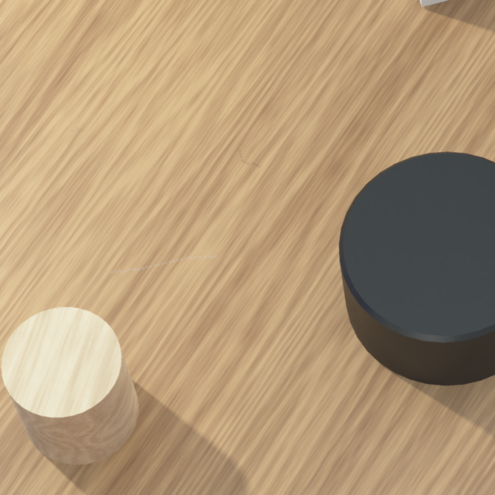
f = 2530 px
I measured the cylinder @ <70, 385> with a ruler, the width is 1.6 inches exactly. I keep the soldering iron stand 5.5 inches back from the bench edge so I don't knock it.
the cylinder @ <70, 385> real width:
1.6 inches
